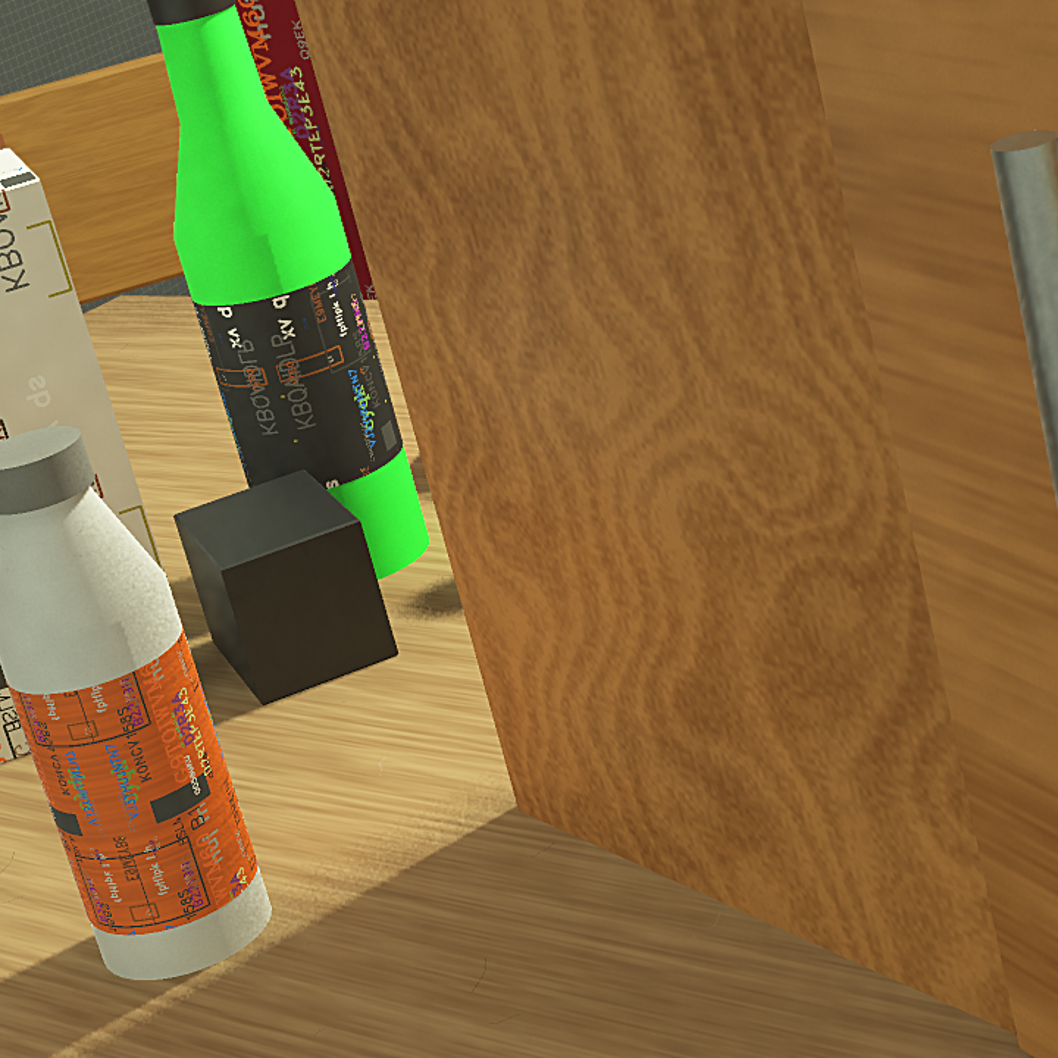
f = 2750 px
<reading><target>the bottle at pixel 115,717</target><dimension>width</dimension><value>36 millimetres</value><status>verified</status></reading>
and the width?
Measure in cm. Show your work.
Physical size = 3.6 cm, as given
So the width is 3.6 cm.
